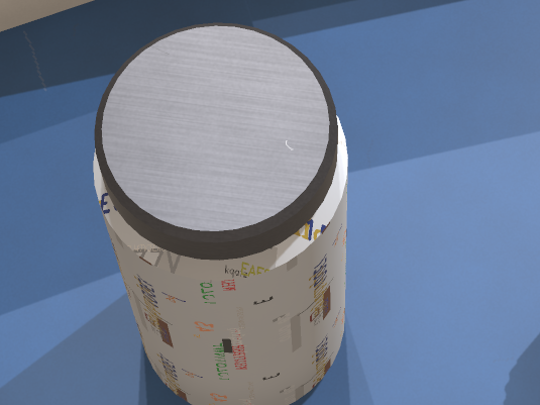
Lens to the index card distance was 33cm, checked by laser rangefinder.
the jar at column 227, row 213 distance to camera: 40cm
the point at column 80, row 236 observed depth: 55cm
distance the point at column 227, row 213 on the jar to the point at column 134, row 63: 5cm
